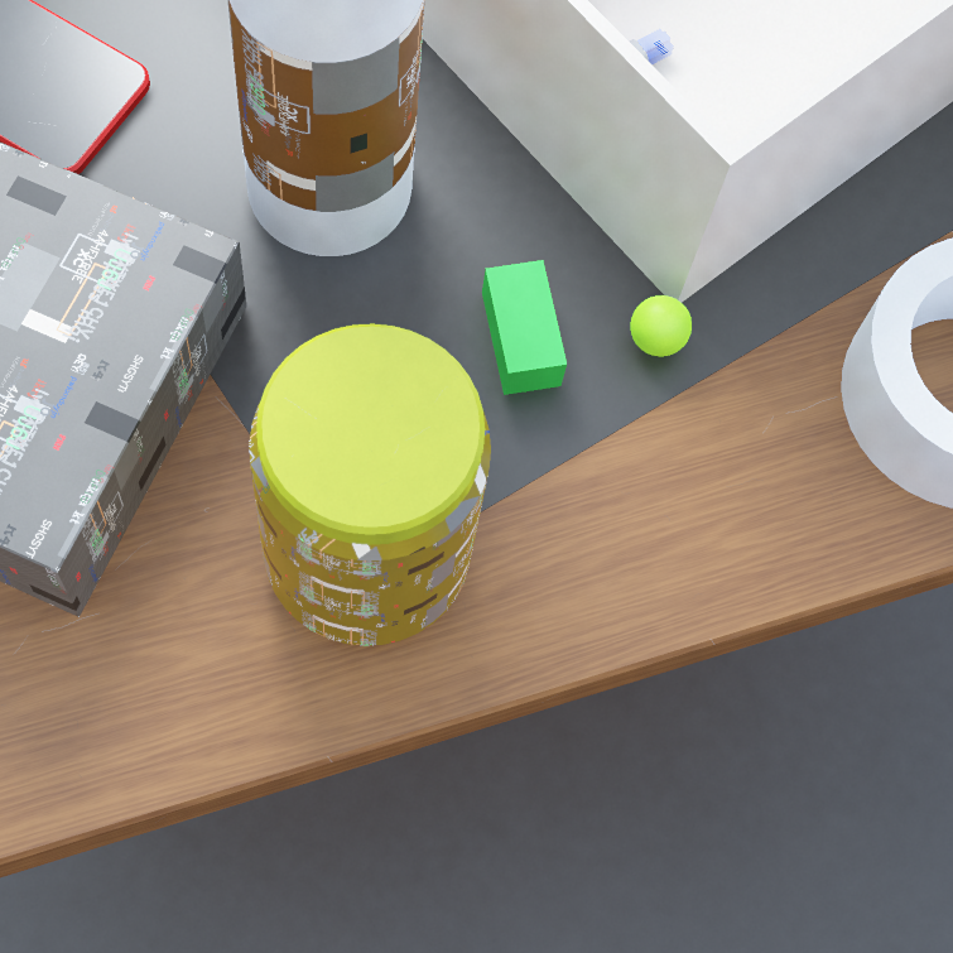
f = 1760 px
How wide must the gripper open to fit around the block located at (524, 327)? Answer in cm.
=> 2.9 cm.
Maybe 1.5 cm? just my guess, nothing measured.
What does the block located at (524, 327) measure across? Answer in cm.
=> 2.9 cm.
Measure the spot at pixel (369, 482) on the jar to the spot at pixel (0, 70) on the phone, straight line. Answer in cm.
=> 33.2 cm.
